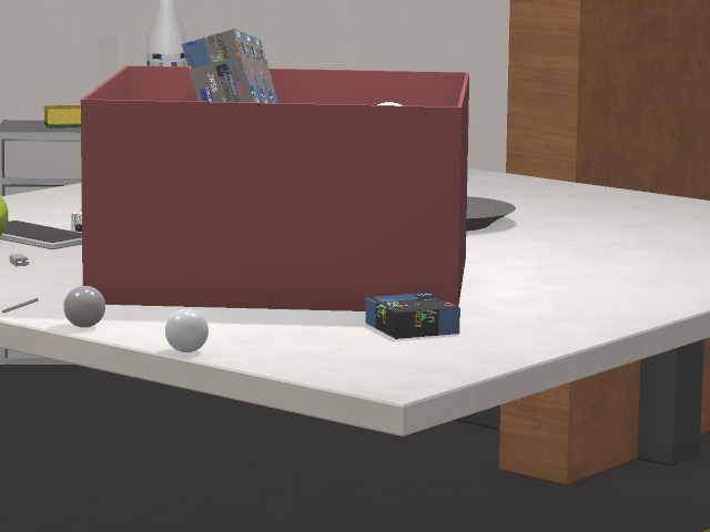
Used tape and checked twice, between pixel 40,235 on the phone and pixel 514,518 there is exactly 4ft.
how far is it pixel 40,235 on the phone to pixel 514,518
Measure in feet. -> 4ft
